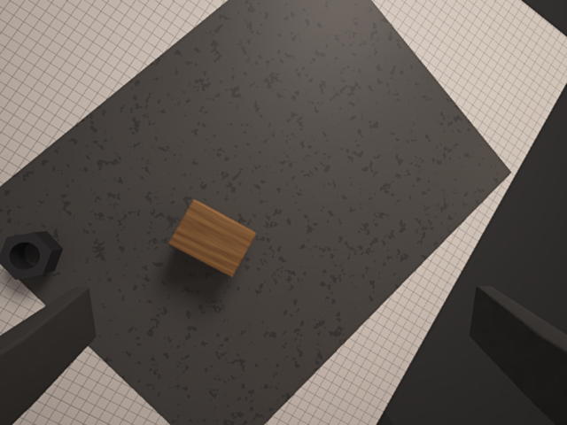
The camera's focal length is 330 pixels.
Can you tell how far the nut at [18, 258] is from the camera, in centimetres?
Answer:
About 25.1 centimeters
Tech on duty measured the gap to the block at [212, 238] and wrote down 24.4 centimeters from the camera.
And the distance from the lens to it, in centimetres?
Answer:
24.4 centimeters
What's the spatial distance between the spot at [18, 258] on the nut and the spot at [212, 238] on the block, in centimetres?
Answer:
About 15 centimeters
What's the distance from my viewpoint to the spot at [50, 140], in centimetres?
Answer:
About 26.3 centimeters
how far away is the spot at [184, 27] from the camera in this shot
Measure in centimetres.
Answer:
About 27.8 centimeters
